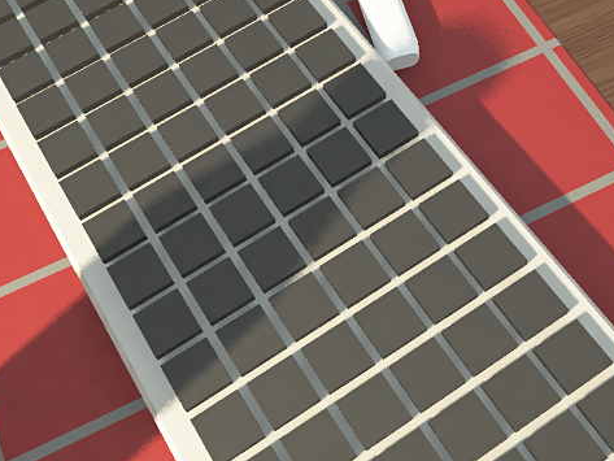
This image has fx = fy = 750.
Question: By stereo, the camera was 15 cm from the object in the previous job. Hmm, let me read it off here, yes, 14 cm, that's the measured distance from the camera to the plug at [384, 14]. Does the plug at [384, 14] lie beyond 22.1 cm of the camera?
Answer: no

